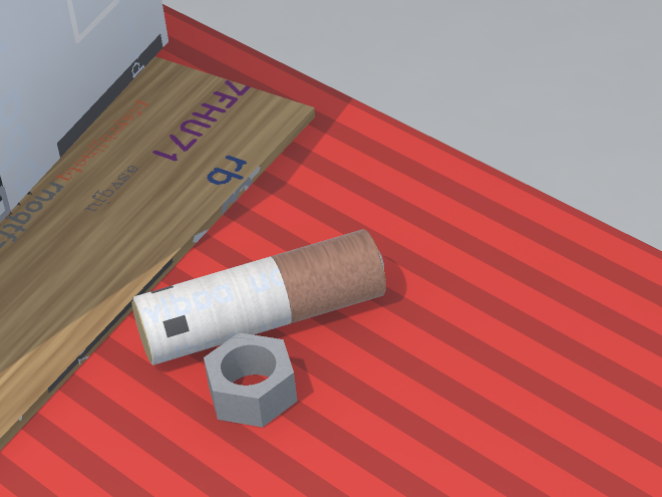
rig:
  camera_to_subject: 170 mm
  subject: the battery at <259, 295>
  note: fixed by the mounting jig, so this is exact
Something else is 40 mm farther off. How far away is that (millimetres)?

210 mm

